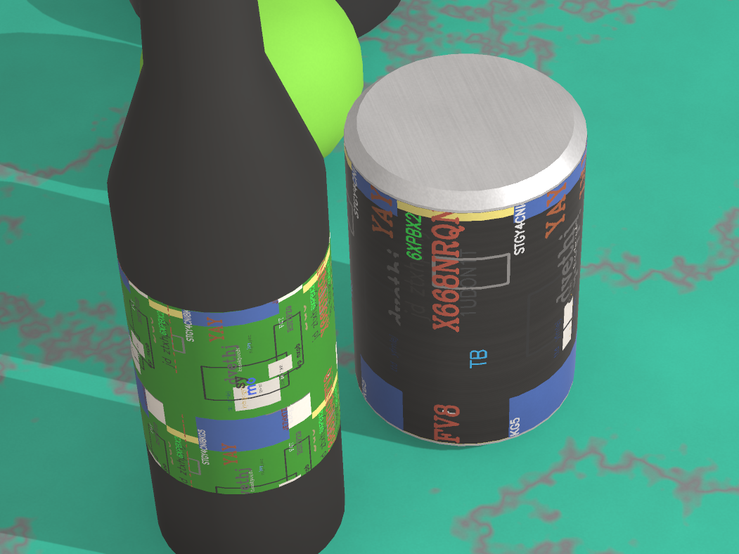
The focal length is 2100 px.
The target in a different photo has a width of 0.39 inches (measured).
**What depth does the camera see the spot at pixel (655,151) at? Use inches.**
31.2 inches

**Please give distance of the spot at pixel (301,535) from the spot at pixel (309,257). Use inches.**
4.3 inches

